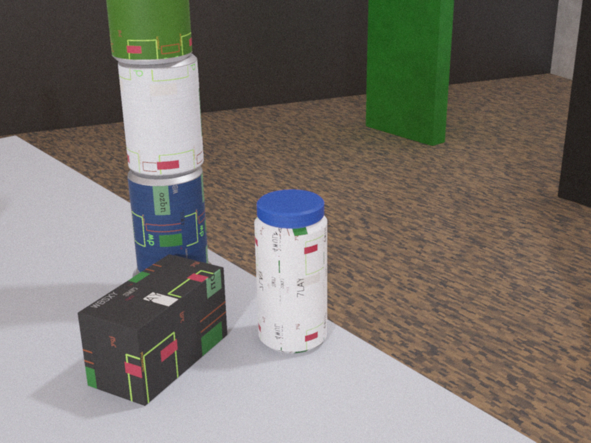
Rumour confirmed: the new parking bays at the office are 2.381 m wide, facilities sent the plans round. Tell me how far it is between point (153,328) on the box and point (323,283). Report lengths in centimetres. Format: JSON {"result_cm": 16.1}
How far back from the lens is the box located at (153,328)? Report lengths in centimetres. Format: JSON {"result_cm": 64}
